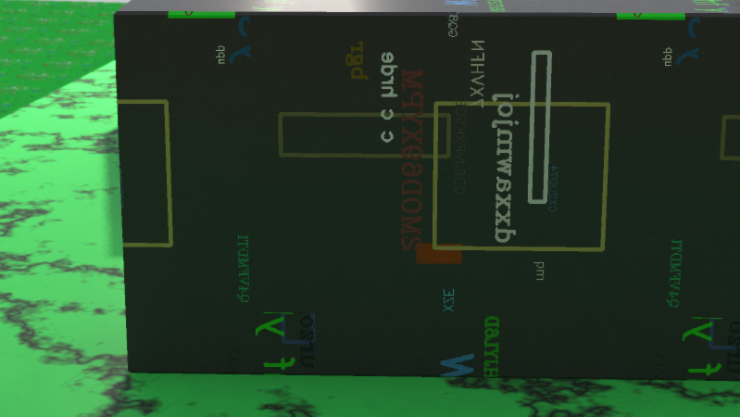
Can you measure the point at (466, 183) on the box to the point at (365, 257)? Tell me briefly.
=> Somewhere around 3.2 centimeters.
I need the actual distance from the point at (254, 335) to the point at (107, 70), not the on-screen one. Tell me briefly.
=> Straight line: 43.3 centimeters.
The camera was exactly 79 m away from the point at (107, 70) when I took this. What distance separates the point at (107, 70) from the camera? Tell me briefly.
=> I think there's been a mix-up: it looks like 79.3 centimeters, not 79 m.
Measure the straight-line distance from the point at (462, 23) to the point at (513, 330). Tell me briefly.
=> About 8 centimeters.
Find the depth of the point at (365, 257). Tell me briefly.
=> The depth is 38.1 centimeters.
